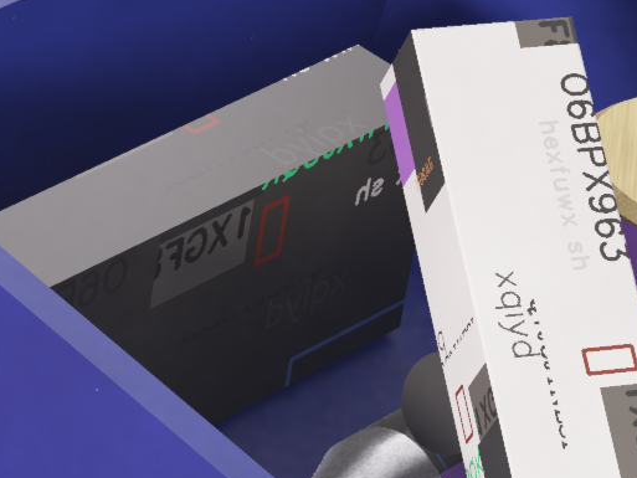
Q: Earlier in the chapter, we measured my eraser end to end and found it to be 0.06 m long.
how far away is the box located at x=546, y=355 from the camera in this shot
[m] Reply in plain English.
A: Approximately 1.46m.
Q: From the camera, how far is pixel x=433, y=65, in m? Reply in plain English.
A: About 1.49m from the camera.
